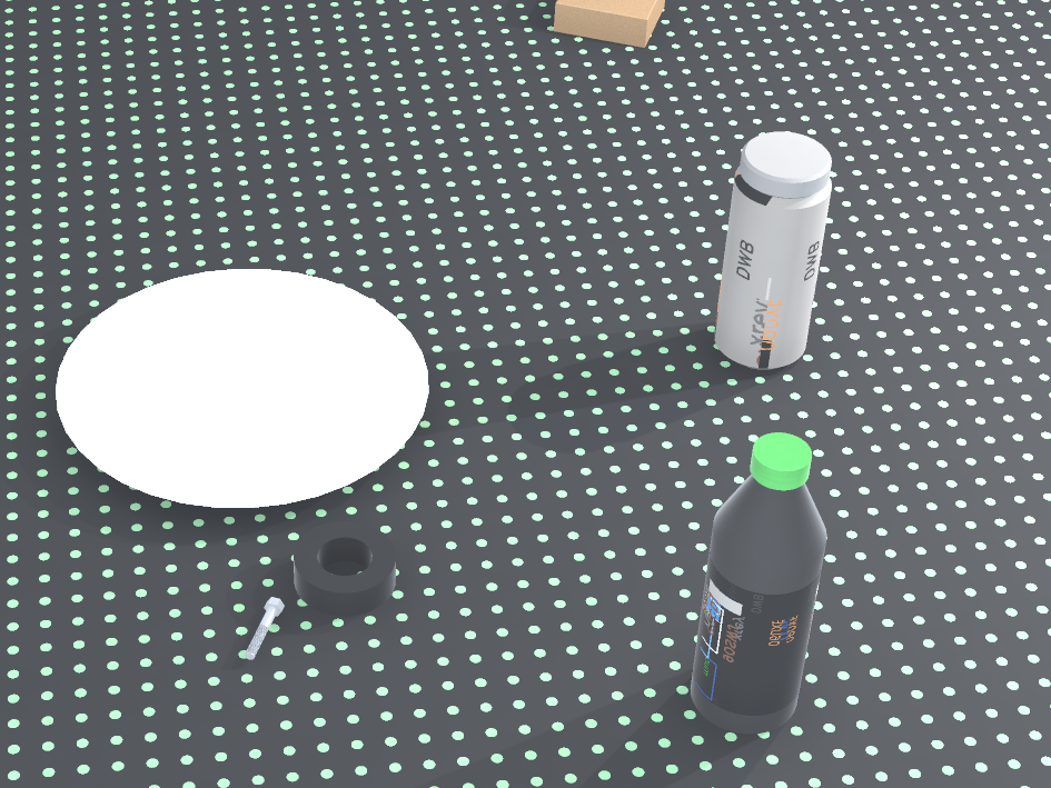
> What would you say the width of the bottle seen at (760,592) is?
Approximately 0.06m.
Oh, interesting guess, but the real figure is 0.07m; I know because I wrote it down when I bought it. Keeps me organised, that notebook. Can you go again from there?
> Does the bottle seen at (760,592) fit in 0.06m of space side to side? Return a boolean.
False
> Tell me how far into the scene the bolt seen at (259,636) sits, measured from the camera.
Approximately 1.6m.
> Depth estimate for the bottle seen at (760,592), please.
Approximately 1.47m.
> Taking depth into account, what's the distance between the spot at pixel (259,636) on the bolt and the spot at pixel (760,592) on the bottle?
Approximately 0.35m.
